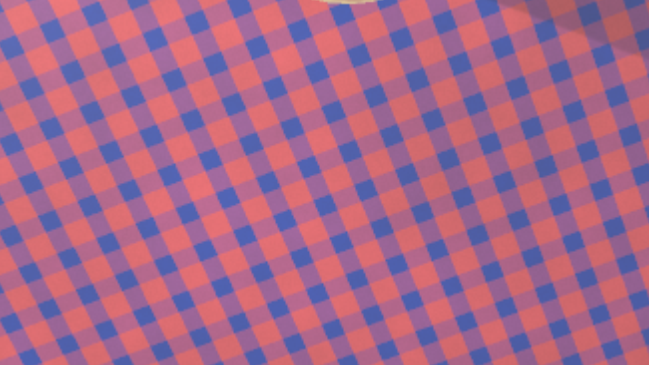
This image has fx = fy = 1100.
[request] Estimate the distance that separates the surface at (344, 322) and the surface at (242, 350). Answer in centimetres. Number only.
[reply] 3.2
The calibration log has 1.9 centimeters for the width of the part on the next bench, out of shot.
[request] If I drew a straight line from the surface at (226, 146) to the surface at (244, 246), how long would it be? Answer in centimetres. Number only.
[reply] 3.1
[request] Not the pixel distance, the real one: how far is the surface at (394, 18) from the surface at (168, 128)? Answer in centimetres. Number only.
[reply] 7.1
